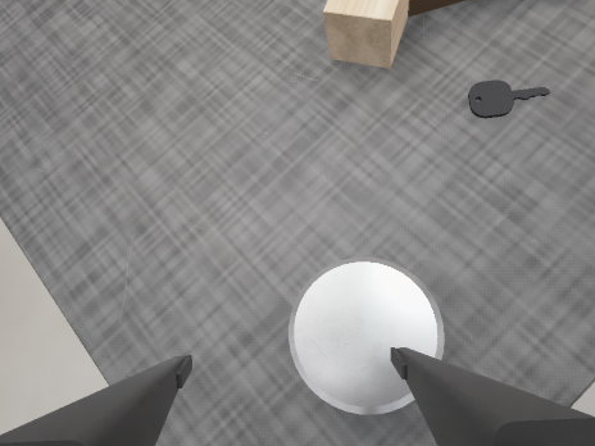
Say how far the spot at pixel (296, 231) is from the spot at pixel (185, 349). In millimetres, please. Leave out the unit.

109

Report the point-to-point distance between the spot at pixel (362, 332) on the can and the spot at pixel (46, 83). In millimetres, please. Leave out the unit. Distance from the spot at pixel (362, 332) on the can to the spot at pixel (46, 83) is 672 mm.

672

